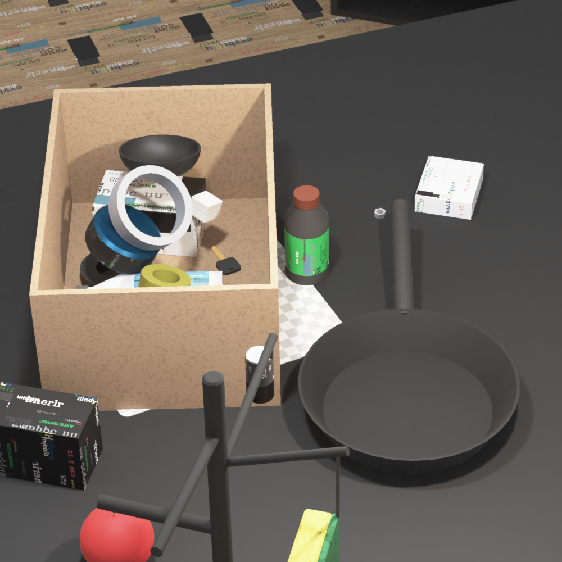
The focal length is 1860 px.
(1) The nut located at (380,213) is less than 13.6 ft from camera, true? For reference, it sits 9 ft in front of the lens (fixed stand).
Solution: Yes.
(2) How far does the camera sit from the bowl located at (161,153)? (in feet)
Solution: 8.7 ft.
